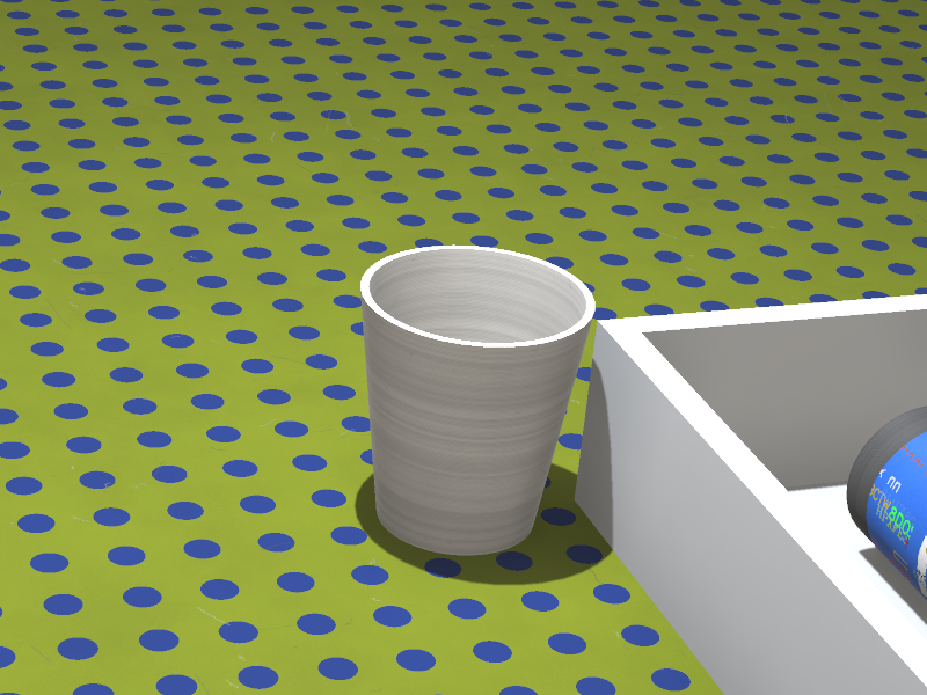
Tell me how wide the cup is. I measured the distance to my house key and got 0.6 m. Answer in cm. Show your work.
Distance: about 85.6 cm
Edges: (366, 371), (561, 426)
Span in pixels = sqrt((561 - 366)^2 + (426 - 371)^2) = 203 px
Focal length: about 2430 px
Physical span = distance * span in pixels / focal length = 85.6 * 203 / 2430 = 7.2 cm
